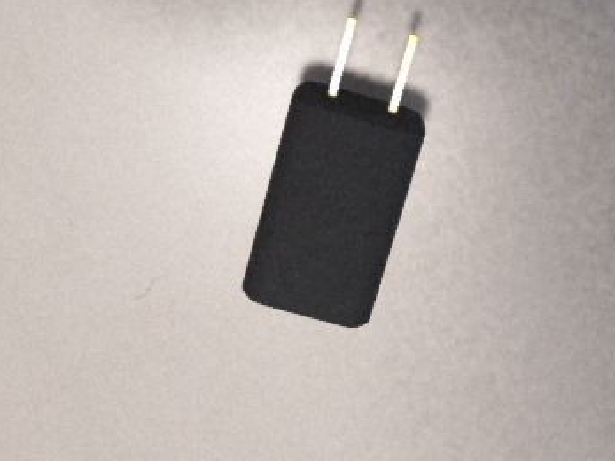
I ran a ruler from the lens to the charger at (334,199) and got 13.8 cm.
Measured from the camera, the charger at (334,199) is 13.8 cm away.
